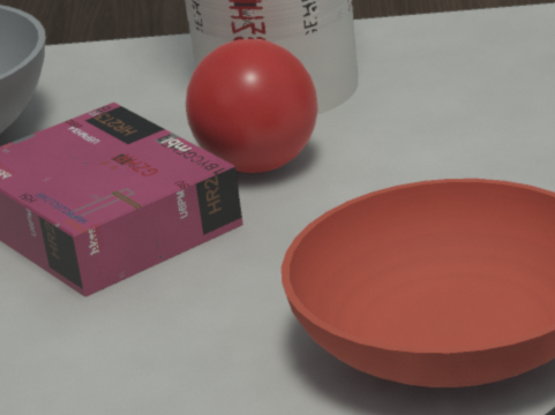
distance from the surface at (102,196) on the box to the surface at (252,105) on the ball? 7.7 cm
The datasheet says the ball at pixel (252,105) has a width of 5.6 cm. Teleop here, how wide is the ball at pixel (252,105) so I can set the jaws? 5.6 cm
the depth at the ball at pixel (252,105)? 75.4 cm
